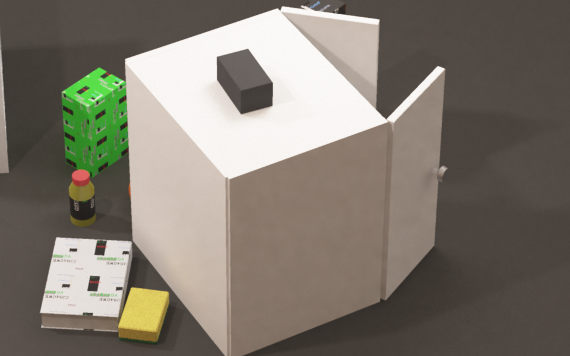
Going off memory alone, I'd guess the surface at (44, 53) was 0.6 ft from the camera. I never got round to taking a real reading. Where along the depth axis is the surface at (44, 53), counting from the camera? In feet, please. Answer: 15.4 ft
